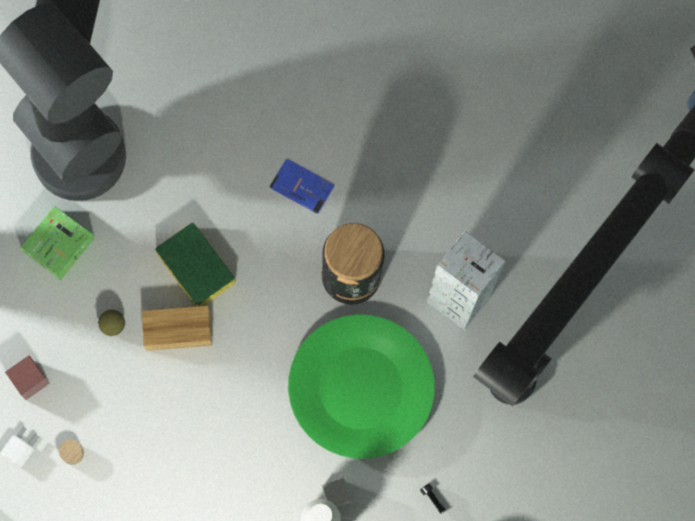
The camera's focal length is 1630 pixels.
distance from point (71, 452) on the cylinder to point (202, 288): 0.31 meters
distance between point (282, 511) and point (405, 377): 0.27 meters
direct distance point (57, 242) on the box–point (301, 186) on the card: 0.38 meters
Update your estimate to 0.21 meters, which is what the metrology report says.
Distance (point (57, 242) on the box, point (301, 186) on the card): 0.21 meters
